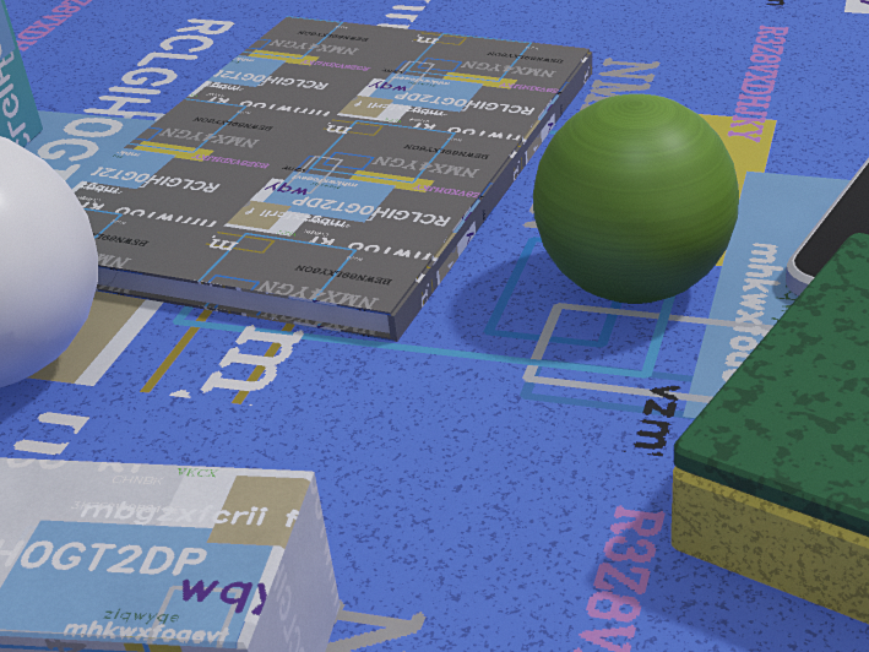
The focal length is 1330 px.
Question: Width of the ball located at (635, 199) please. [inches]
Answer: 2.1 in.

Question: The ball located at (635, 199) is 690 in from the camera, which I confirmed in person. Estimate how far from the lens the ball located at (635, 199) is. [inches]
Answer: 690 in can't be right. It looks like about 13.3 in.

